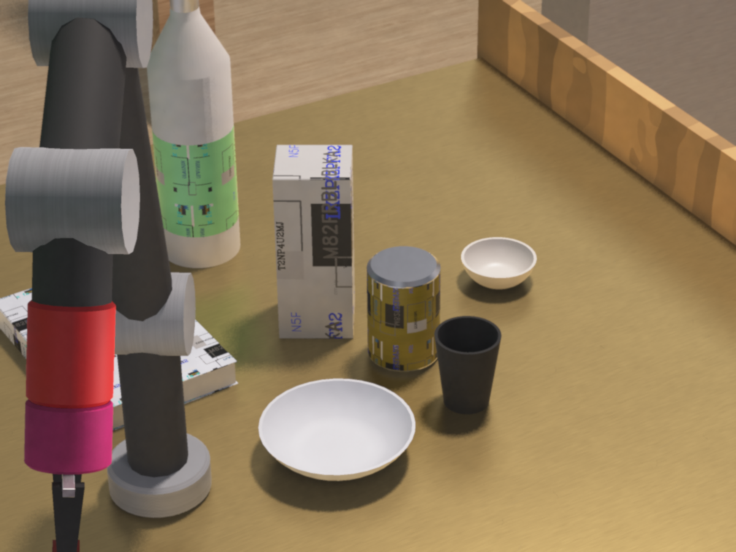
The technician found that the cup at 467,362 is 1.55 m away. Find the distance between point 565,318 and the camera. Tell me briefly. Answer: The camera is 1.71 m from point 565,318.
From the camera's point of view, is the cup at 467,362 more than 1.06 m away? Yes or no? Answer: Yes.
